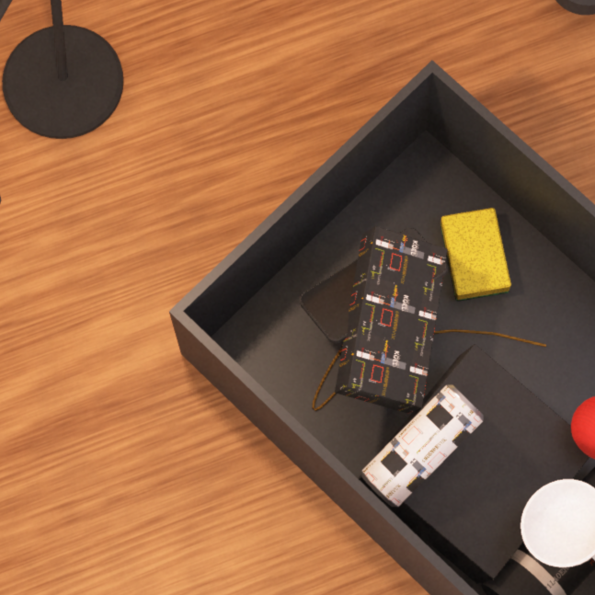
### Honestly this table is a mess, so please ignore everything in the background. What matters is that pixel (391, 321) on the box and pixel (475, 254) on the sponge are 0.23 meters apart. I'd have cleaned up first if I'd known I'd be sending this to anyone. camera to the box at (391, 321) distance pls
2.7 meters.

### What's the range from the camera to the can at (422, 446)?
2.6 meters.

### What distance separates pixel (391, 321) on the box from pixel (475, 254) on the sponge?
0.23 meters.

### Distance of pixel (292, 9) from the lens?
3.02 meters.

